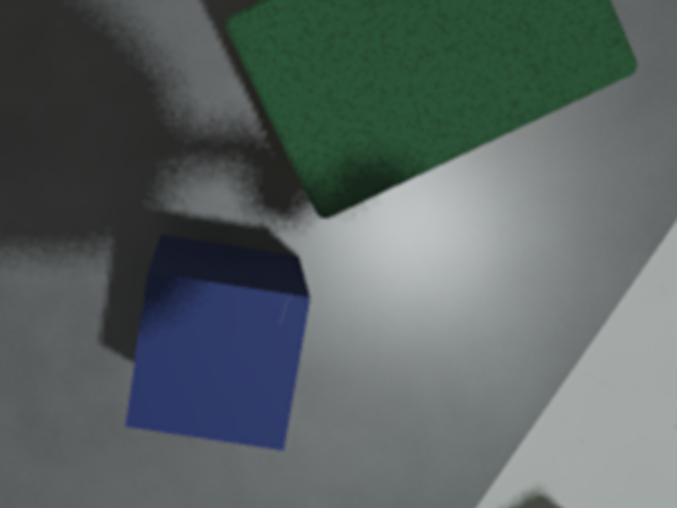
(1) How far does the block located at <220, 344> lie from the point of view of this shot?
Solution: 23.6 cm
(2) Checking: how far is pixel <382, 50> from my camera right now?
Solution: 22.9 cm
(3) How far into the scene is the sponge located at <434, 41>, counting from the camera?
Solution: 23 cm
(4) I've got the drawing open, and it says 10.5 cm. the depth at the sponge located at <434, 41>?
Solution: 10.5 cm
